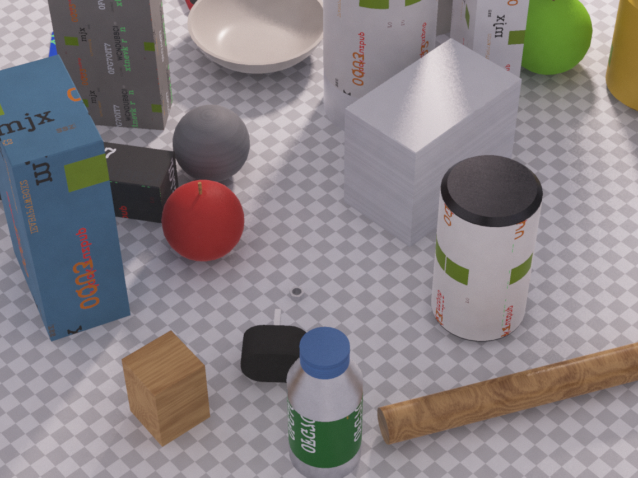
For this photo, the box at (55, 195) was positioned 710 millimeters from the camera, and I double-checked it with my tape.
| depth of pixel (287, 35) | 970 millimeters |
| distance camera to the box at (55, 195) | 710 millimeters |
